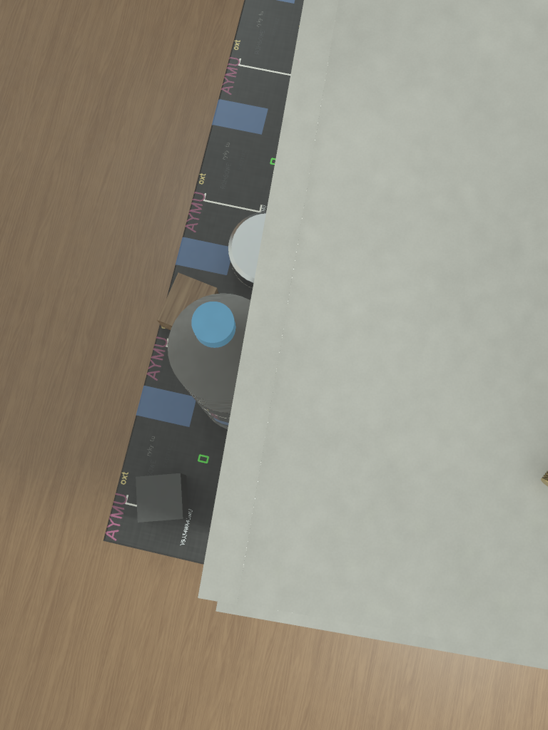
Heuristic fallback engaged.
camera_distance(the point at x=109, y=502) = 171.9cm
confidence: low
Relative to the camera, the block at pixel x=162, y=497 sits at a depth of 77.1cm.
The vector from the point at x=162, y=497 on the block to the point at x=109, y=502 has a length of 79cm.
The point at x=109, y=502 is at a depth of 151.9cm.
